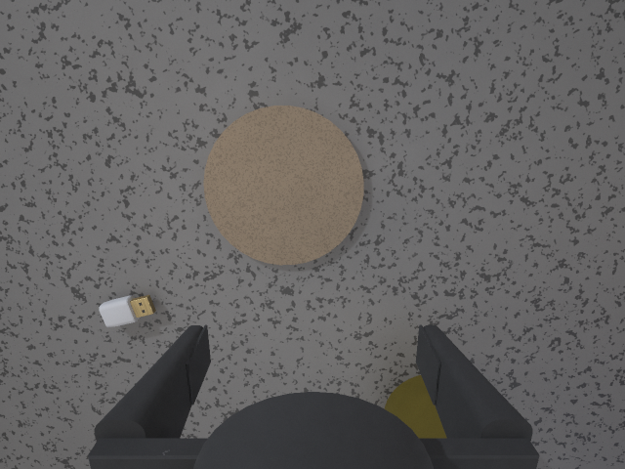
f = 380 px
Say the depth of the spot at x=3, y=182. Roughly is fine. 0.23 metres.
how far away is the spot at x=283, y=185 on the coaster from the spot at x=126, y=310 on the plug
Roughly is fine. 0.13 metres.
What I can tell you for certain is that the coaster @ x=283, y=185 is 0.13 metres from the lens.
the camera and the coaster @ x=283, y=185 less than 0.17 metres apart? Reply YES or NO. YES.
